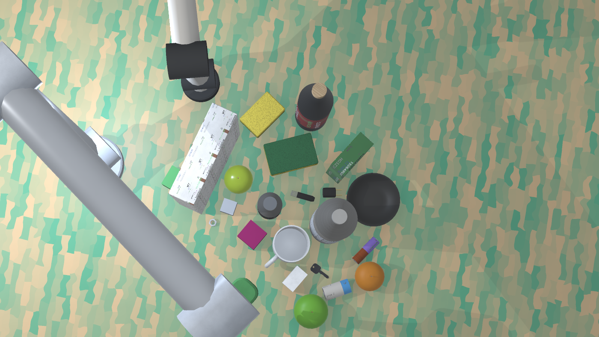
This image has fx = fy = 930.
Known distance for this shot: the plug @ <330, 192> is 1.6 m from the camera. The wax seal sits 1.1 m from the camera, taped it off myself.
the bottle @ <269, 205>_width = 0.04 m
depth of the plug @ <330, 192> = 1.6 m
